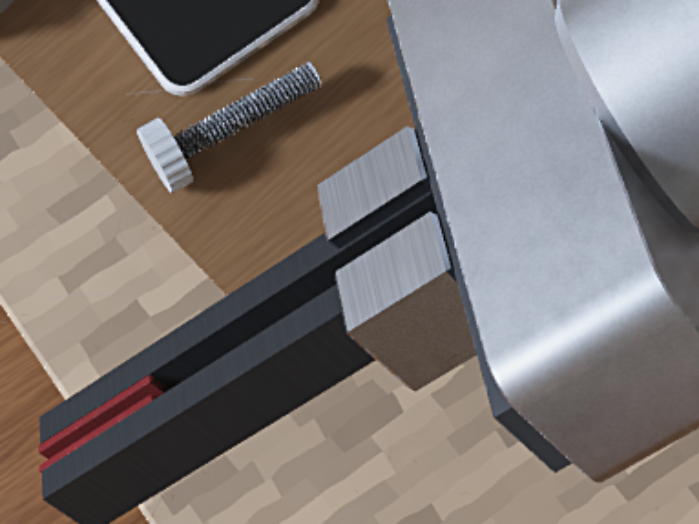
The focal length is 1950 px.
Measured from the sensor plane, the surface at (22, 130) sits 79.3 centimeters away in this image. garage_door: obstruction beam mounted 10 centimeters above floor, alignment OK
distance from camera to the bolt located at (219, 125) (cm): 77.5
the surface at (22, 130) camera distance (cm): 79.3
